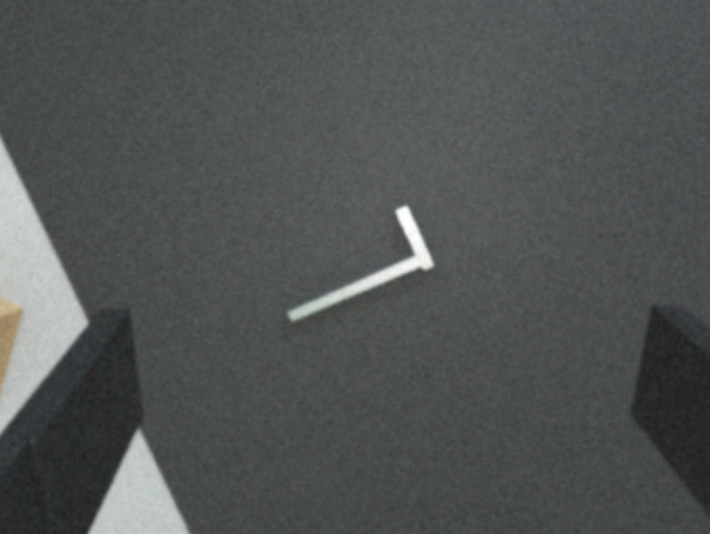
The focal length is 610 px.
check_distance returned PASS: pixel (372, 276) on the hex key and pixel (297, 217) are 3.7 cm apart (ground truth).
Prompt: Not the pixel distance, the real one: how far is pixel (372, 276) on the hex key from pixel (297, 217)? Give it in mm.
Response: 37

